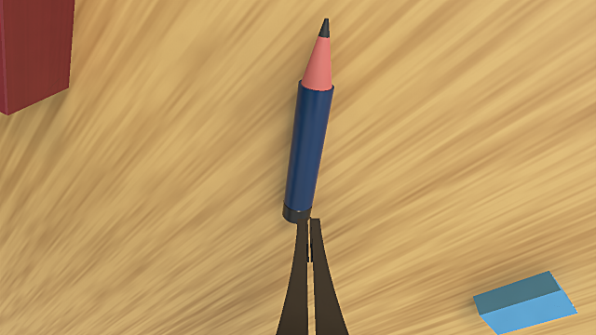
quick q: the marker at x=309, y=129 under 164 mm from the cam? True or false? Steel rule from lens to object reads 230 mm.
false
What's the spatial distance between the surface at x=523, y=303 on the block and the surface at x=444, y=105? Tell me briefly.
It comes to 203 mm.
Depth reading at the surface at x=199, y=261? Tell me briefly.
The depth is 364 mm.
